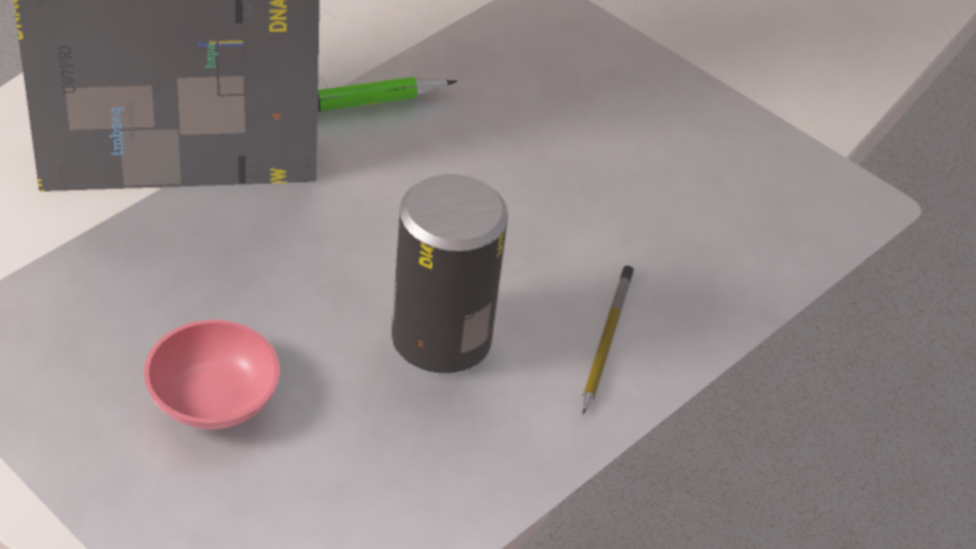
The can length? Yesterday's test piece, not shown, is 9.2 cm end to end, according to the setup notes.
13.2 cm
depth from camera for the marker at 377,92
128.6 cm
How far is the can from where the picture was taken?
103.4 cm
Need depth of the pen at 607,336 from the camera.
112.1 cm
